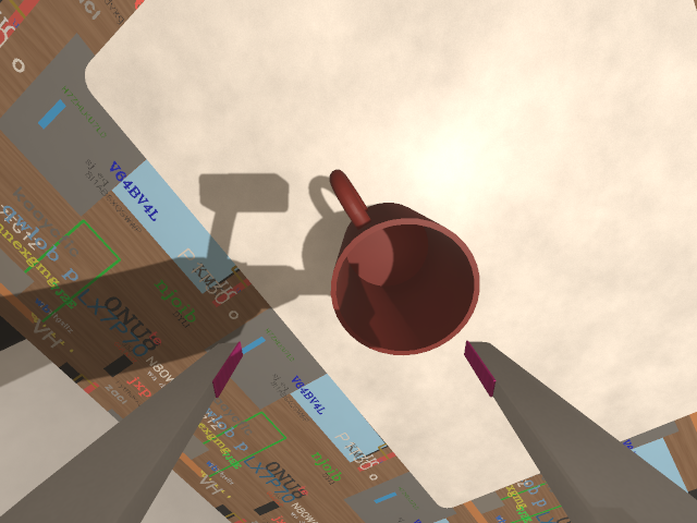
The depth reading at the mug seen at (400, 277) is 24.6 centimetres.
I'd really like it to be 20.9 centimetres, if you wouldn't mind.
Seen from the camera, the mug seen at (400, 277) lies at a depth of 24.6 centimetres.
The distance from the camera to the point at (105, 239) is 25.3 centimetres.
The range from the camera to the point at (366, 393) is 29.1 centimetres.
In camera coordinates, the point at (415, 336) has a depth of 16.5 centimetres.
